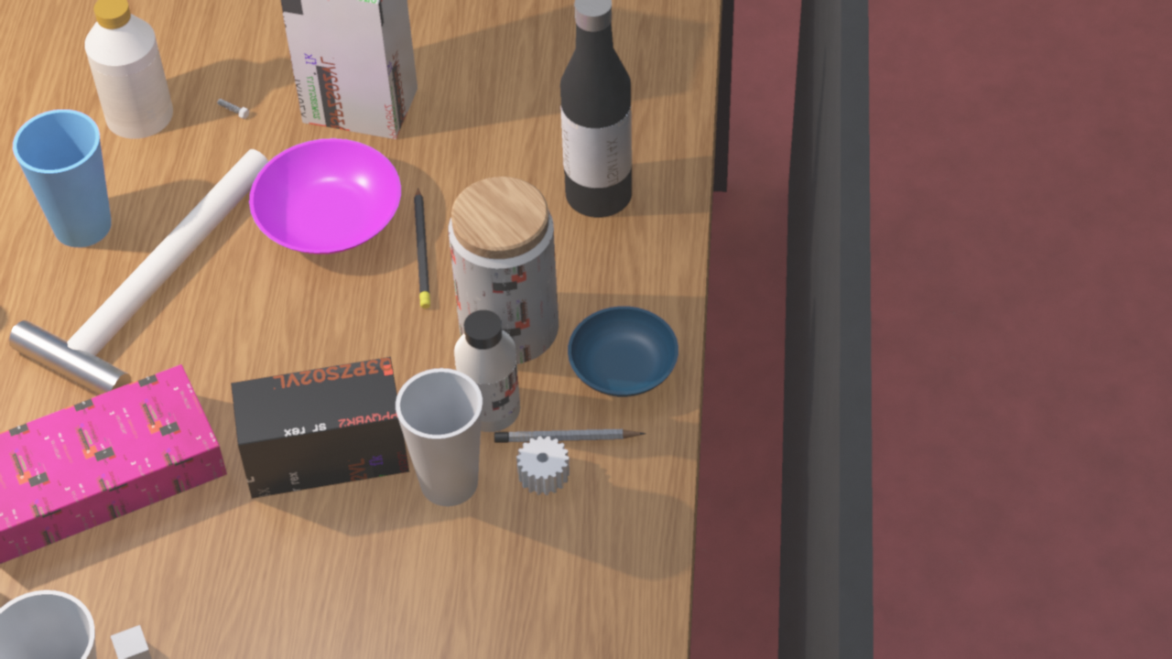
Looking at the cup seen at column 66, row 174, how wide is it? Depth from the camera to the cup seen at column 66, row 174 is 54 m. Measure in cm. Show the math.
54 m can't be right, so I'll go by the picture.
Depth ≈ 189.1 cm
Opposite edges: (35, 195), (103, 161)
Size in pixels = √((103 - 35)² + (195 - 161)²) = 76 px
Focal length ≈ 2230 px
True size = depth · size in pixels / focal length = 189.1 · 76 / 2230 = 6.4 cm
